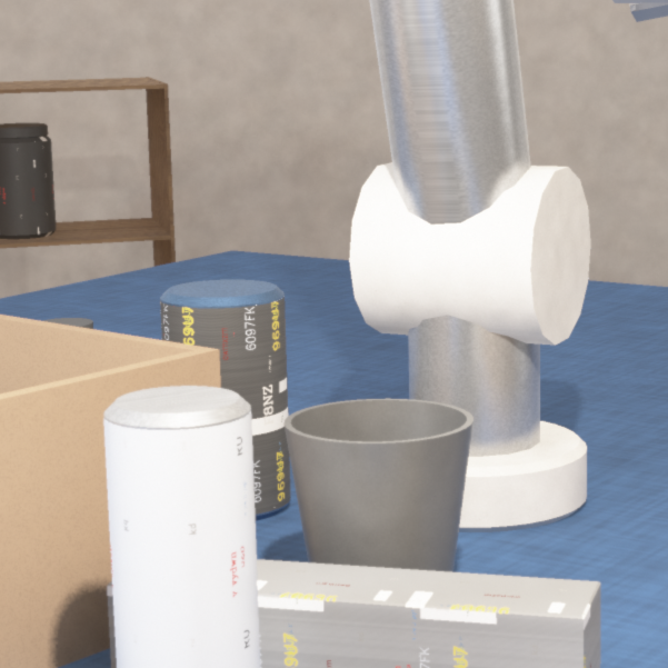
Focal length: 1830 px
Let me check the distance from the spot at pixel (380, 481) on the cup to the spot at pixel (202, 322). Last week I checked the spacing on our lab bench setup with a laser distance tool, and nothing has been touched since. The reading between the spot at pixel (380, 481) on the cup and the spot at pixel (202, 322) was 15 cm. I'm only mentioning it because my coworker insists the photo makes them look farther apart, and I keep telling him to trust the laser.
15 cm
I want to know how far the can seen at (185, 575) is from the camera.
roughly 47.1 cm
